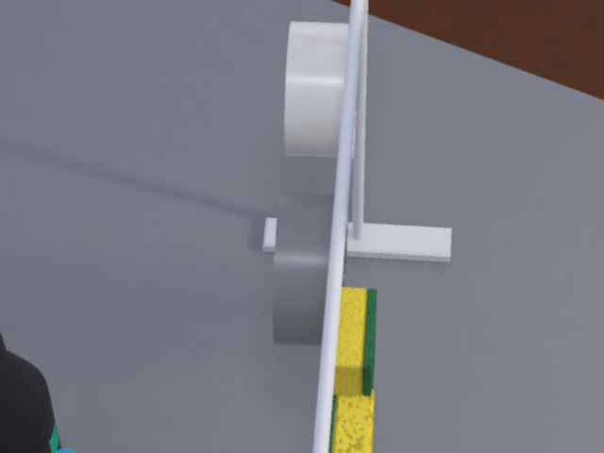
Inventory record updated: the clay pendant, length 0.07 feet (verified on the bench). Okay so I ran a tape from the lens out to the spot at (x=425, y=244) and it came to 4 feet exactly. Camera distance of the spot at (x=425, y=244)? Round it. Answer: It's 4 feet, as stated.
